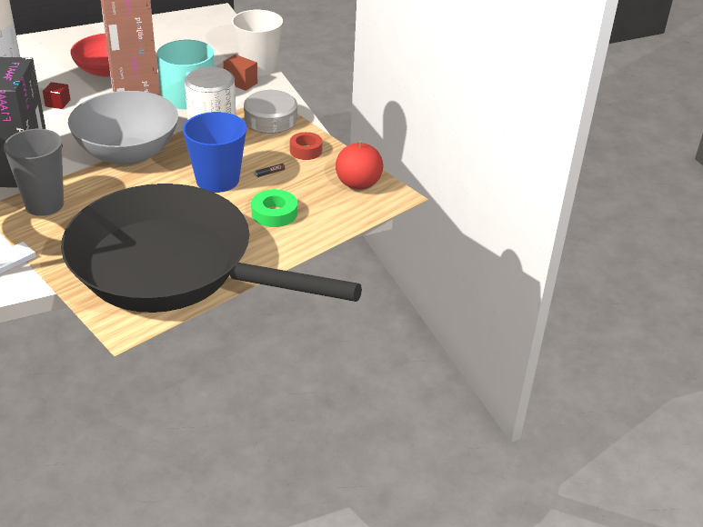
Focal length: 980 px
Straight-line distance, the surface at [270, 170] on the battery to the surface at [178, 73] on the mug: 0.25 m.
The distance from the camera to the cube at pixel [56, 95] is 1.56 m.
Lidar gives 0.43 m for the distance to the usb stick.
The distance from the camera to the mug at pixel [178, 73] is 1.55 m.
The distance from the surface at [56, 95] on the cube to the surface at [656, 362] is 1.29 m.
